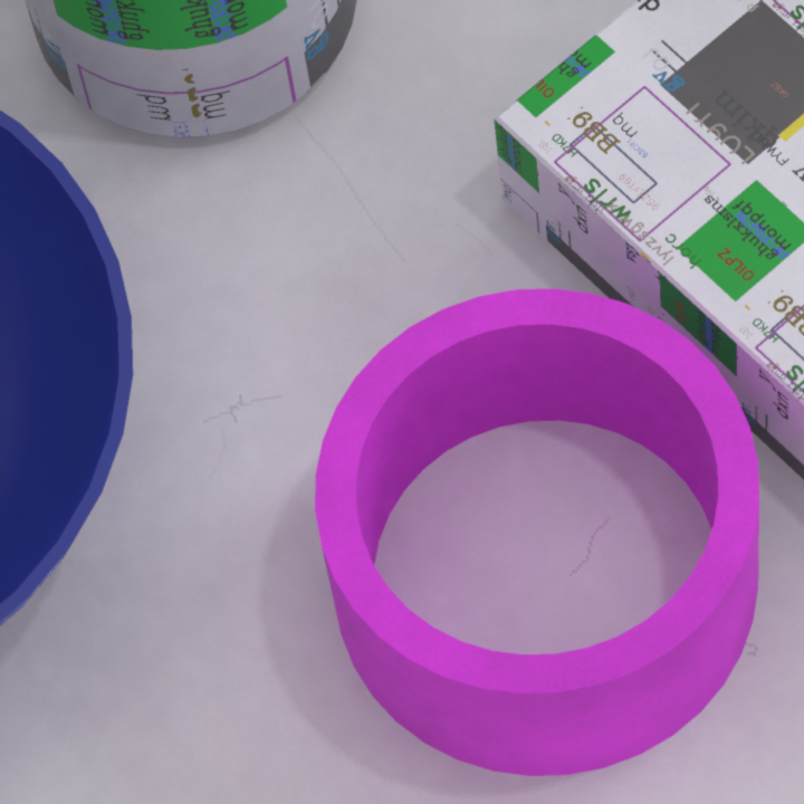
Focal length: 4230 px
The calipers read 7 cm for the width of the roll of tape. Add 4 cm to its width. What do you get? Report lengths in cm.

11 cm

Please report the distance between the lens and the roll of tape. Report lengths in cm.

70.9 cm

